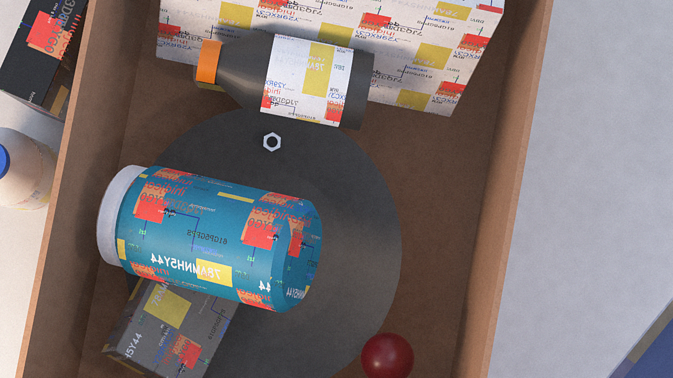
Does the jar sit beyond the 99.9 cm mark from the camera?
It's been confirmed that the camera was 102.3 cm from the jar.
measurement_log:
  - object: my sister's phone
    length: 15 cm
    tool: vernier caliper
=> Yes.
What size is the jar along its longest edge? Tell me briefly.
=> Along its longest axis, the jar measures 16.4 cm.
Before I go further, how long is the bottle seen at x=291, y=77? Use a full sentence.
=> The longest visible dimension of the bottle seen at x=291, y=77 is 12.5 cm.
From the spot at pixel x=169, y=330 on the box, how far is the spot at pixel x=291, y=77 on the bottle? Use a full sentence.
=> In the real scene, the spot at pixel x=169, y=330 on the box and the spot at pixel x=291, y=77 on the bottle are separated by 22.1 cm, point to point.
